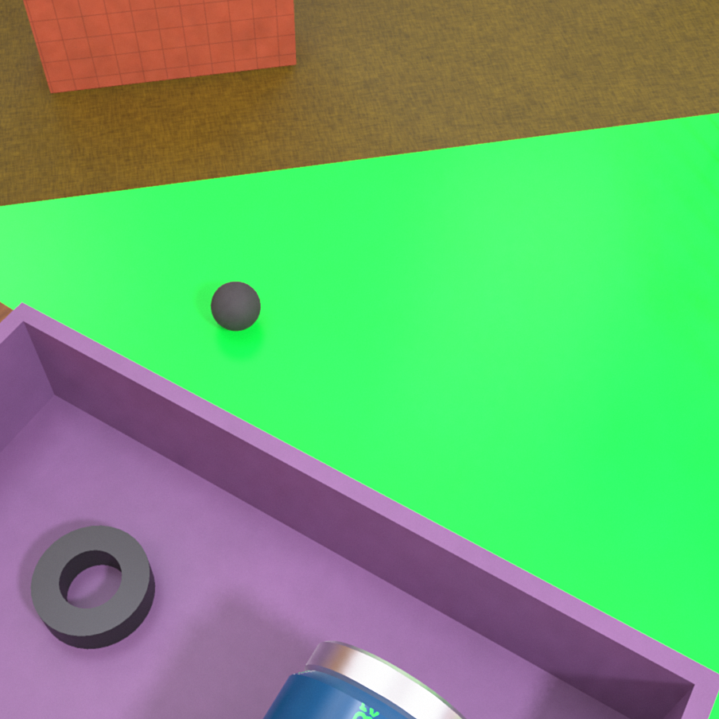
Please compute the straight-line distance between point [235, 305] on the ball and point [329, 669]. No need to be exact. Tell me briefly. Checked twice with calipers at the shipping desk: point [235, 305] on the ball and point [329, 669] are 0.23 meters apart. Straight line: 0.23 meters.
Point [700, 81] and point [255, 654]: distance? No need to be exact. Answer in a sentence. I get 1.68 meters.
